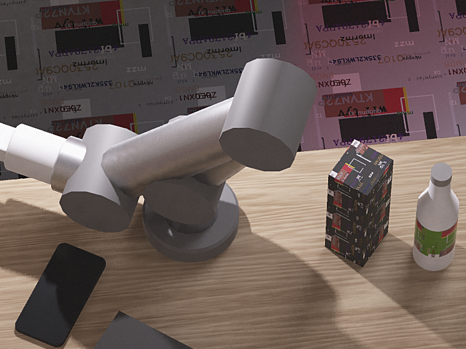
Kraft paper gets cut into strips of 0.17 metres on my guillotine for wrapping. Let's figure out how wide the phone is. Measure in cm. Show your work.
Depth ≈ 542.5 cm
Edge pixels: (37, 282), (83, 307)
Span in pixels = √((83 − 37)² + (307 − 282)²) = 52 px
Focal length ≈ 3770 px
Actual span = depth × span in pixels / focal length = 542.5 × 52 / 3770 = 7.5 cm
